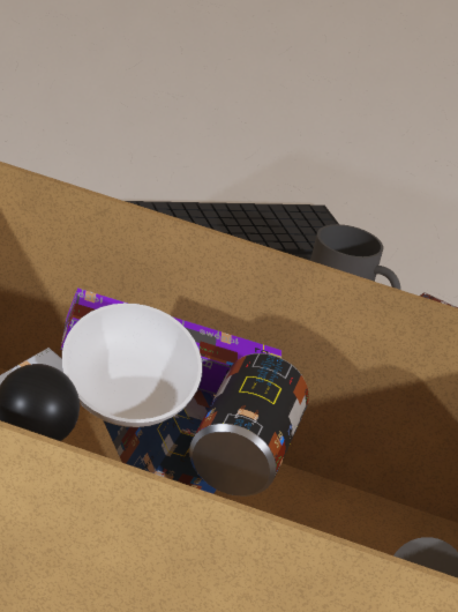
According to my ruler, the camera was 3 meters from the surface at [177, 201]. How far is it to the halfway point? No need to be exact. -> 1.5 meters
